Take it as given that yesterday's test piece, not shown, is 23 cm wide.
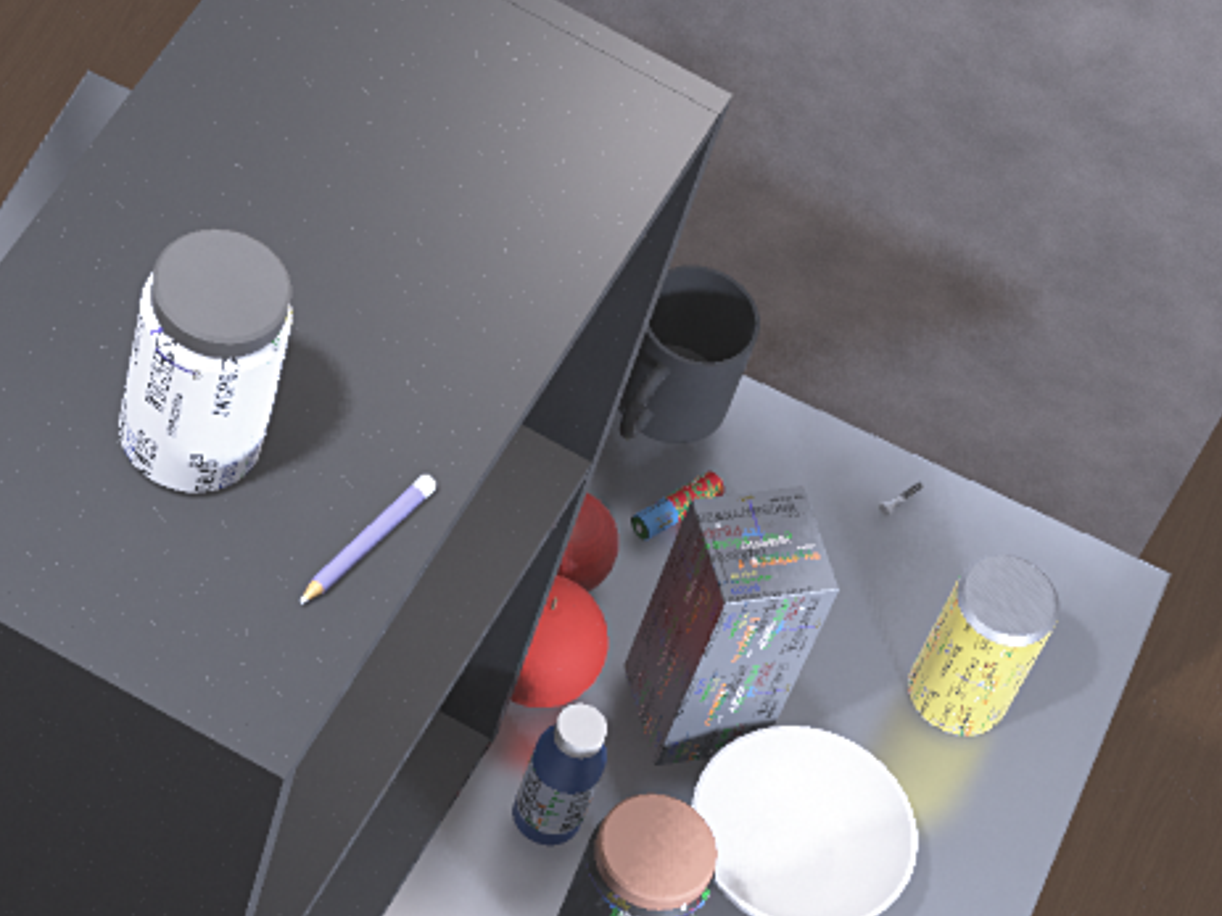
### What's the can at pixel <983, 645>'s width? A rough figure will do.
6 cm.

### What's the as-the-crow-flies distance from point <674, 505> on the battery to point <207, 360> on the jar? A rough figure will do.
93 cm.

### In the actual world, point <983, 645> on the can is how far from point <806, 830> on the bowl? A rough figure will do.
16 cm.

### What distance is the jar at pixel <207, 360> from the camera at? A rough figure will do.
183 cm.

